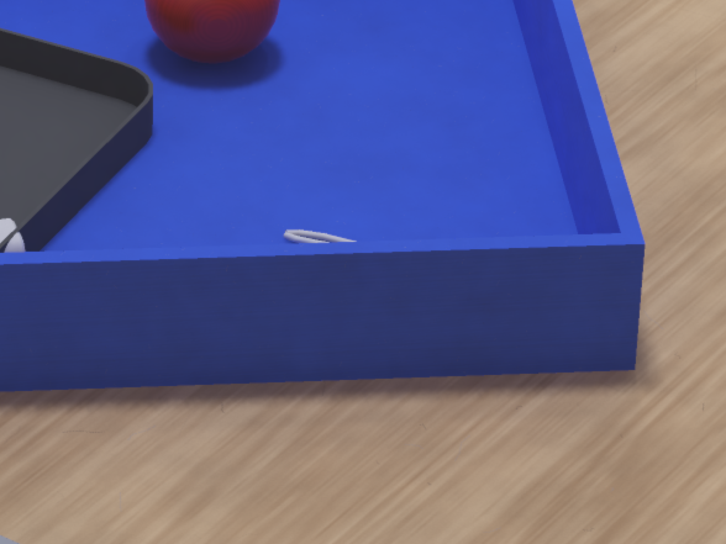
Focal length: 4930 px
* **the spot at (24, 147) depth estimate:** 2.6m
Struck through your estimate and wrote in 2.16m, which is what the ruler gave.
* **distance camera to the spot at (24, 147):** 2.16m
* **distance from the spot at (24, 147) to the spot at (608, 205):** 0.28m
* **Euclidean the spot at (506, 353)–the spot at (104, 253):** 0.17m
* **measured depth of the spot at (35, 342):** 2m
